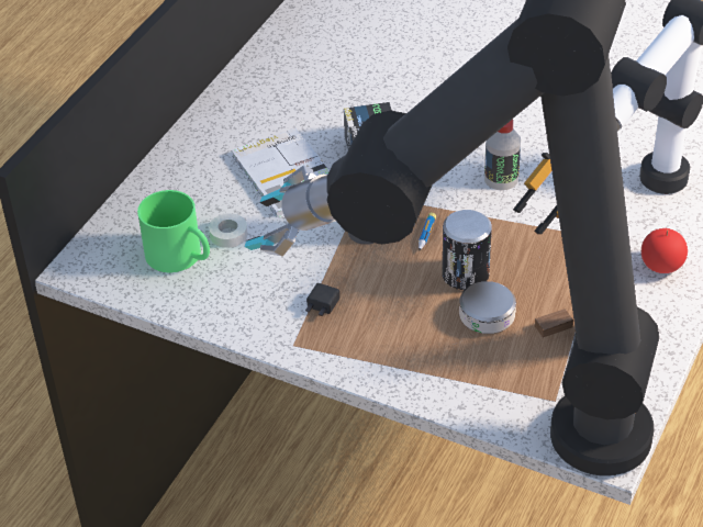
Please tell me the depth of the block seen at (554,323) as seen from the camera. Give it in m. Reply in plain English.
2.32 meters from the camera.
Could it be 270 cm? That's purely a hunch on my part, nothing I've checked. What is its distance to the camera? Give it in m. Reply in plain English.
I'd say 2.32 meters.
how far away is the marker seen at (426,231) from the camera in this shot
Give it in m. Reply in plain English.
The camera is 2.48 meters from the marker seen at (426,231).
